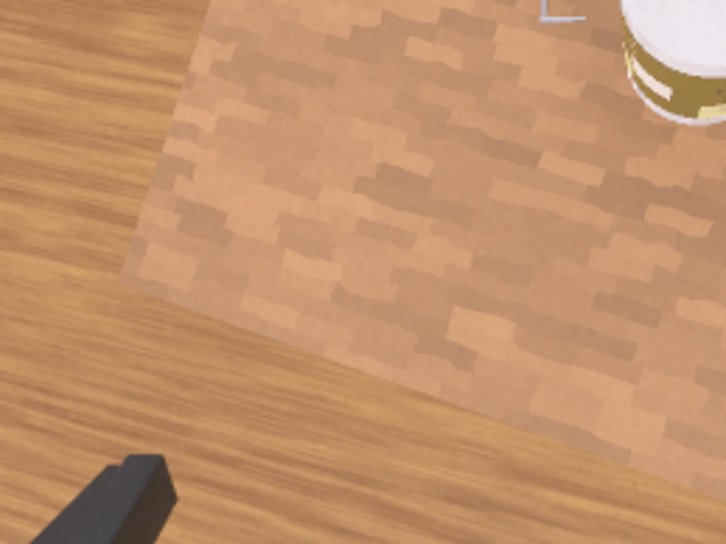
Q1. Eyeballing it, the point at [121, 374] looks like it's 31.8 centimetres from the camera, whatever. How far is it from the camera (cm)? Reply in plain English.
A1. The camera is 41 centimetres from the point at [121, 374].

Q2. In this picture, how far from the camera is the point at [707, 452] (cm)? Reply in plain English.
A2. Depth: 29.7 centimetres.

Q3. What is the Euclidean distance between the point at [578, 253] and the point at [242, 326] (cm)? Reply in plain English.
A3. Roughly 17.2 centimetres in a straight line.

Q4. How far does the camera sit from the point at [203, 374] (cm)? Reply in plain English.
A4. Maybe 39.2 centimetres.

